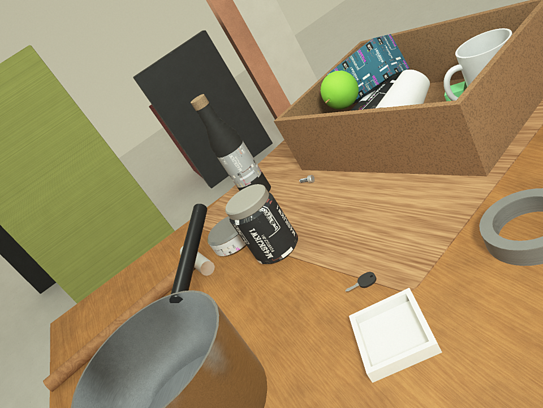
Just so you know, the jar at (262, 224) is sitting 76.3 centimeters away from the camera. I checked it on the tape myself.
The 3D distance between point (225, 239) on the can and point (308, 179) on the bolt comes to 19.9 centimeters.
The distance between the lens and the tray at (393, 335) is 56.5 centimeters.
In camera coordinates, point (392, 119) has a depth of 75.5 centimeters.
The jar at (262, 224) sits 76.3 centimeters from the camera.
